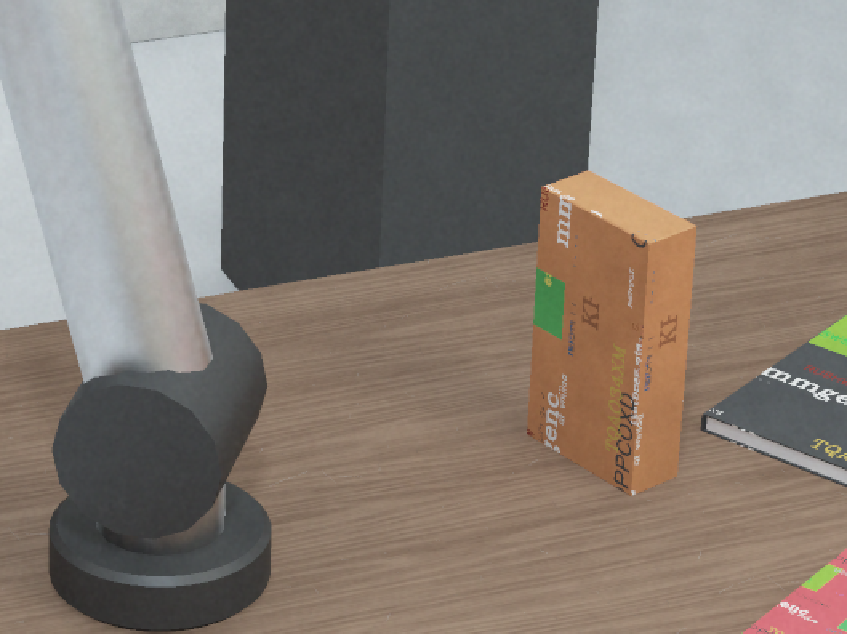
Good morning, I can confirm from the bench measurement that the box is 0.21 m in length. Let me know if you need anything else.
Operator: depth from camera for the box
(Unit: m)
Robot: The depth is 2.62 m.
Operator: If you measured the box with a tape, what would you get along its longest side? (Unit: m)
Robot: The answer is 0.21 m.
